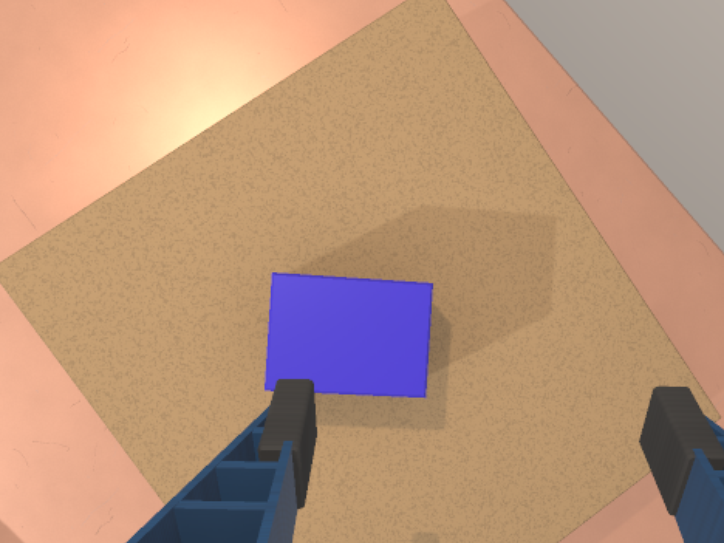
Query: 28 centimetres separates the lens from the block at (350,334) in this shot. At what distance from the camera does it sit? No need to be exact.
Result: 28 centimetres
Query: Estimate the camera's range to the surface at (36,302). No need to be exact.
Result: 32 centimetres
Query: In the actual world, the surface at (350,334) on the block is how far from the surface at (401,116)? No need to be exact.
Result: 12 centimetres
